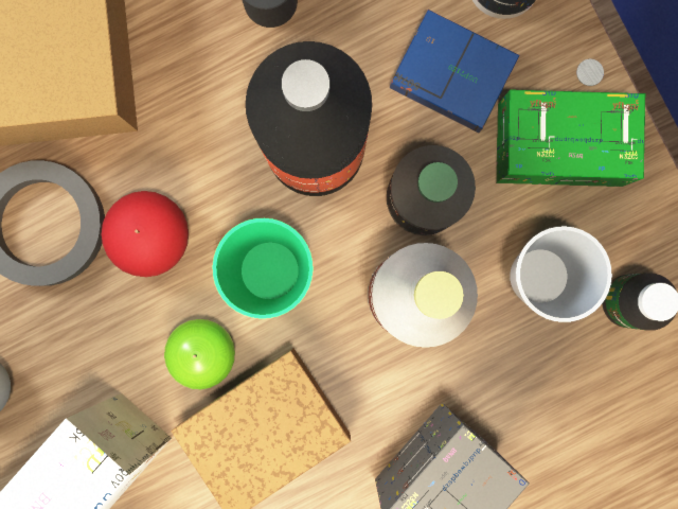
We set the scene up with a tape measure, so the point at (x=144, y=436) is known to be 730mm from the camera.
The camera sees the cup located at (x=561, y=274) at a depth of 788mm.
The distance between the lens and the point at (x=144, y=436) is 730mm.
